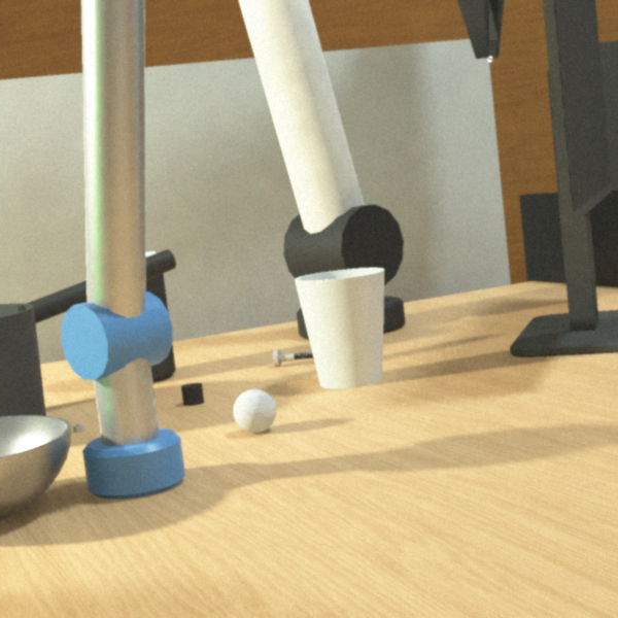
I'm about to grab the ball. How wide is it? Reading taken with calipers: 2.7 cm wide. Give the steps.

True span = 2.7 cm, as given
Answer: 2.7 cm
